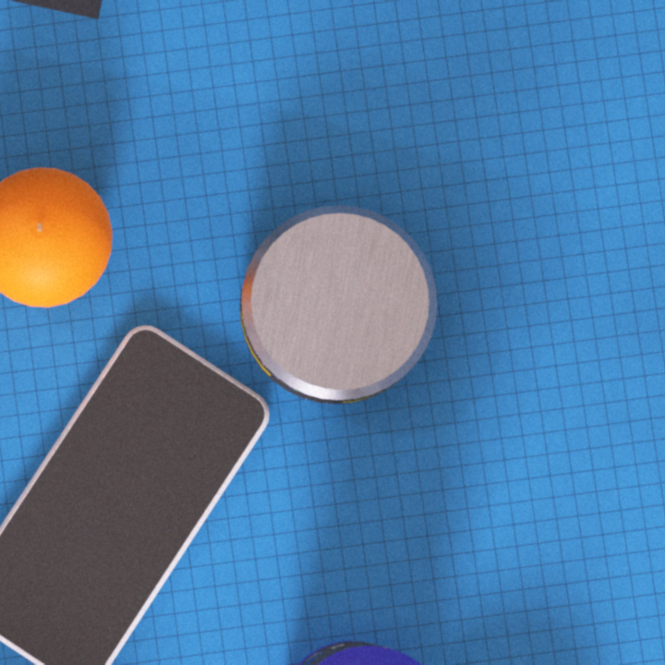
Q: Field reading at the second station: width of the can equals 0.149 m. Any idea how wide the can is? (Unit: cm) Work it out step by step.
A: Physical size = 14.9 cm (from the question)
No estimate is needed, so the answer is 14.9 cm.
